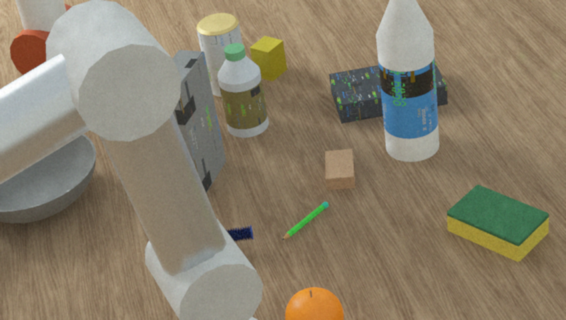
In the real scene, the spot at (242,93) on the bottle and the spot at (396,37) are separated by 0.272 m, point to point.
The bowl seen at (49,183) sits 1.551 m from the camera.
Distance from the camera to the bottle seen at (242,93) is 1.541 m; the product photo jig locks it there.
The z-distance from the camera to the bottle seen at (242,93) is 1.541 m.
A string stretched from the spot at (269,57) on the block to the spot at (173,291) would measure 0.68 m.
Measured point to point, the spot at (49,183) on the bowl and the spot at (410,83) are 0.552 m apart.
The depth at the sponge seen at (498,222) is 1.31 m.
